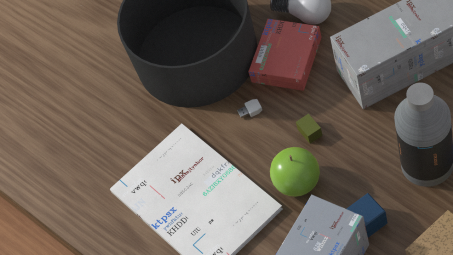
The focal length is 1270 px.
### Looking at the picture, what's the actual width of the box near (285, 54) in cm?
8 cm

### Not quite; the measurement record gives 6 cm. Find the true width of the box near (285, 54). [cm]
6 cm

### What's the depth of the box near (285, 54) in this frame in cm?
131 cm

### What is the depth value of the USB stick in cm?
129 cm

